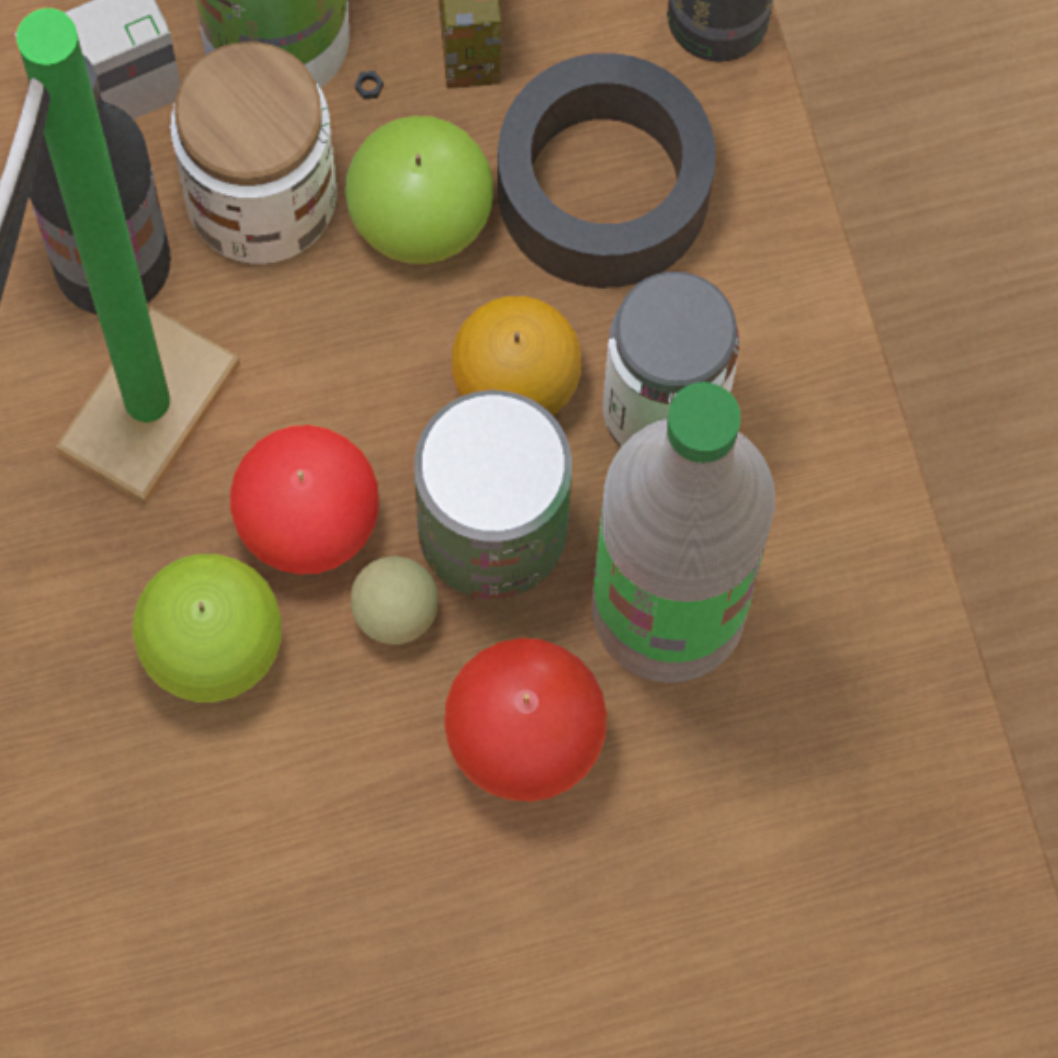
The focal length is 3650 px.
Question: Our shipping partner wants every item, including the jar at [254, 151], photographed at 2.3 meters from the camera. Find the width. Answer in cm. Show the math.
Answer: Distance from the camera ≈ 176.4 cm
Edge pixels: (177, 162), (330, 143)
Apparent span = √((330 − 177)² + (162 − 143)²) = 154 px
Physical span = distance from the camera × apparent span / focal length = 176.4 × 154 / 3650 = 7.4 cm
